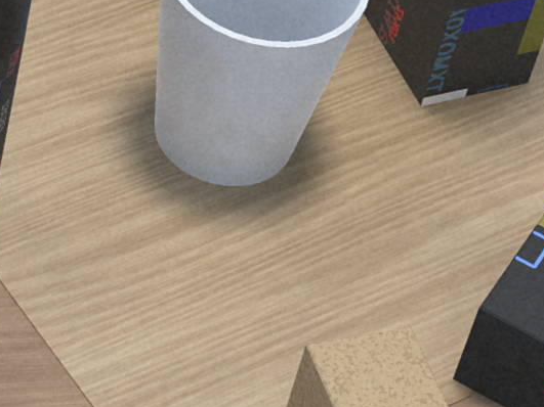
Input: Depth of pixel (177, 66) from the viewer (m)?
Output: Its depth is about 1.32 m.
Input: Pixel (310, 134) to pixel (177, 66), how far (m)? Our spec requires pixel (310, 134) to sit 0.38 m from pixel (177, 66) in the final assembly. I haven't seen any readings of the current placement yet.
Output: Straight line: 0.1 m.
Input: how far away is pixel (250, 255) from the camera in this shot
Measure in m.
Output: Approximately 1.34 m.
